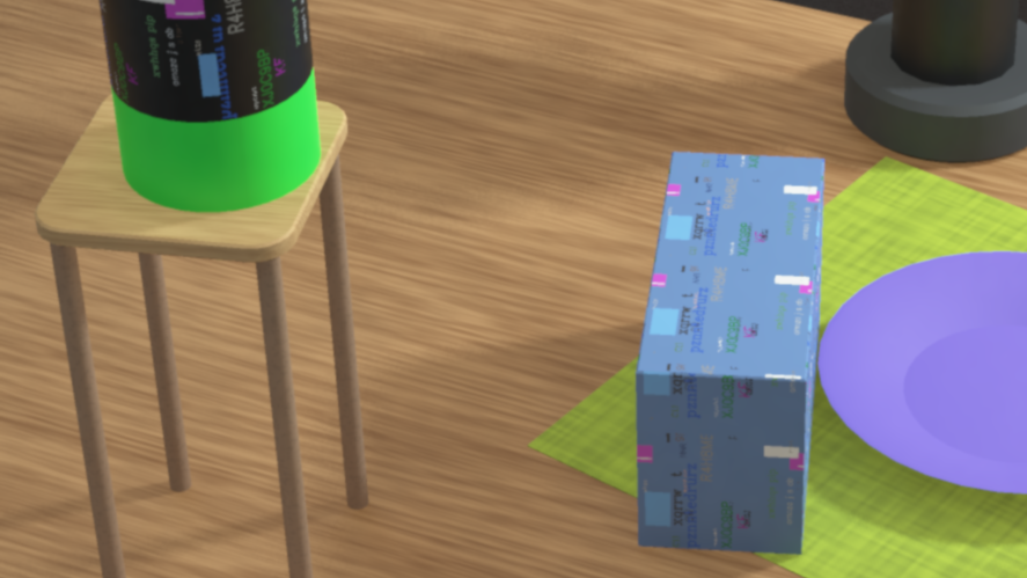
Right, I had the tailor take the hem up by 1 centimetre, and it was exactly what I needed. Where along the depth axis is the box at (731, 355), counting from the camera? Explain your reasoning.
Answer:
Actual size ~ 7.3 cm
Opposite edges: (640, 347), (815, 356)
Apparent size = sqrt((815 - 640)**2 + (356 - 347)**2) = 175 px
Focal length ~ 2780 px
Depth = focal length * actual size / apparent size = 2780 * 7.3 / 175 = 116.0 cm
